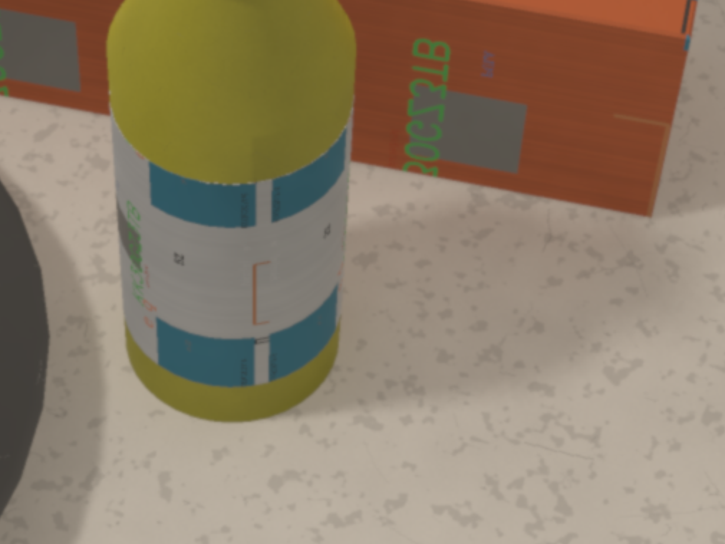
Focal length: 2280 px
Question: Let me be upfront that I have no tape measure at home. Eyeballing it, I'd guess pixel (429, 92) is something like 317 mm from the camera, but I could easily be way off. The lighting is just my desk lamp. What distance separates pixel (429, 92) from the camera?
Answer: 584 mm

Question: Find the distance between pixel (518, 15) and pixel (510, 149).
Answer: 48 mm

